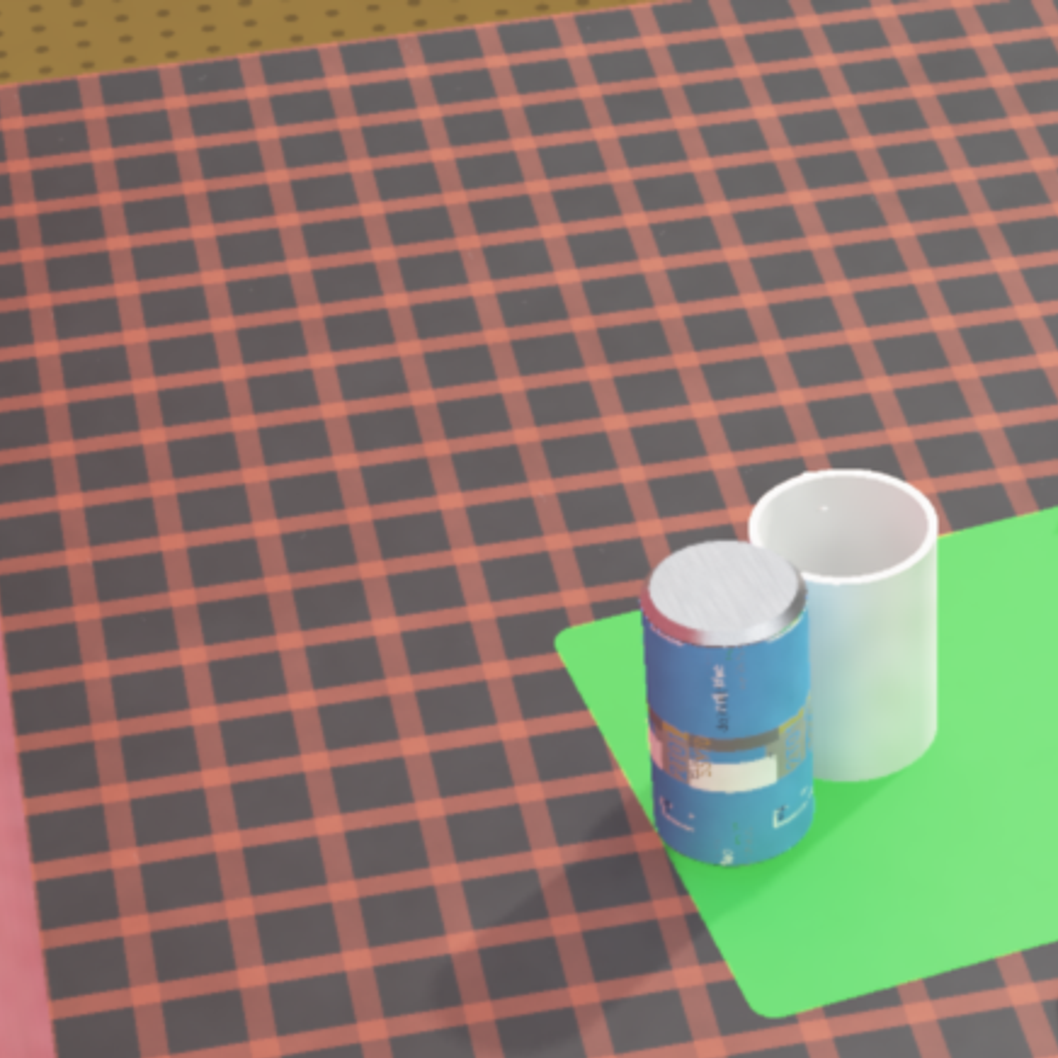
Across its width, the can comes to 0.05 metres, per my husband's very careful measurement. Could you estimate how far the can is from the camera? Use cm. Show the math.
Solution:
True span = 5.0 cm (from the question)
Endpoints: (646, 705), (808, 701)
Span in the image = √((808 − 646)² + (705 − 701)²) = 162 px
Focal length ≈ 4010 px
Distance = focal length × true span / span in the image = 4010 × 5.0 / 162 = 123.8 cm
